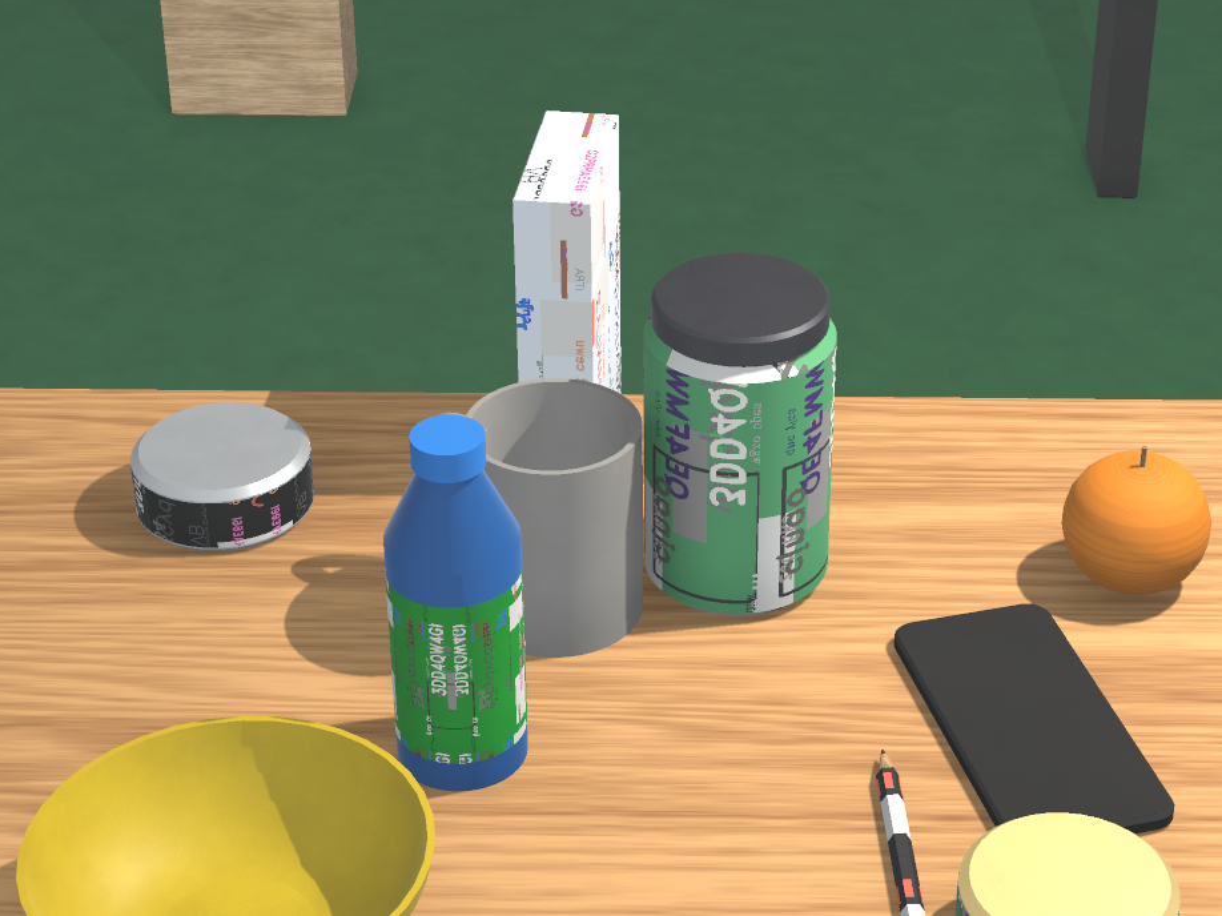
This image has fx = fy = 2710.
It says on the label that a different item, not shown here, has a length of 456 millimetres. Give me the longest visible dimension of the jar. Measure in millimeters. 164 millimetres end to end.
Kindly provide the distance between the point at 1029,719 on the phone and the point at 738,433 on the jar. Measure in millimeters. Approximately 176 millimetres.
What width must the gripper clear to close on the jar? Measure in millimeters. The jar: about 83 millimetres.
